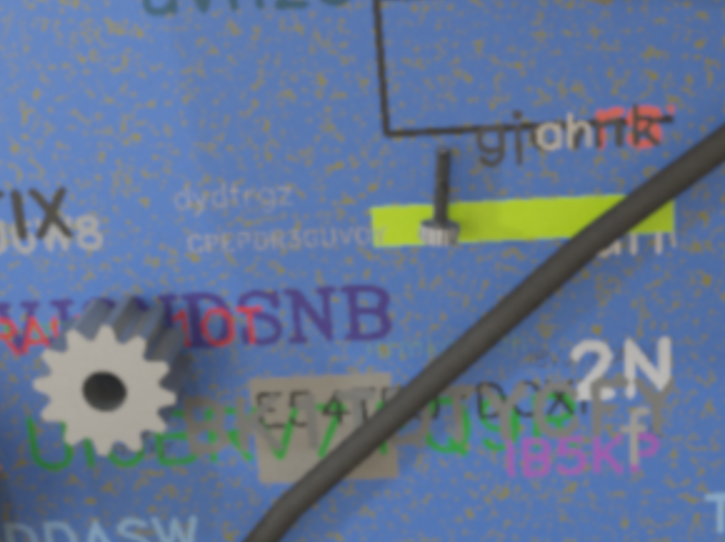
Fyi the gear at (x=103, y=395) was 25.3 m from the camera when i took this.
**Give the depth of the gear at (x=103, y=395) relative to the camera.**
It looks closer to 25.3 cm, so I'd double-check that 25.3 m.

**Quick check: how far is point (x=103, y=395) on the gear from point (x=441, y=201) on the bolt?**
Roughly 7.1 cm in a straight line.

